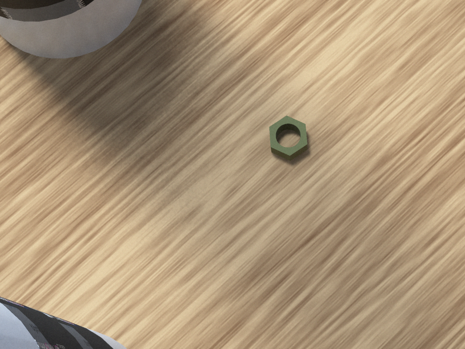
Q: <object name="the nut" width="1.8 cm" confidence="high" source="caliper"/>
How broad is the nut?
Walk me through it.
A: Physical size = 1.8 cm (from the question)
There's nothing to calculate: the width is 1.8 cm.
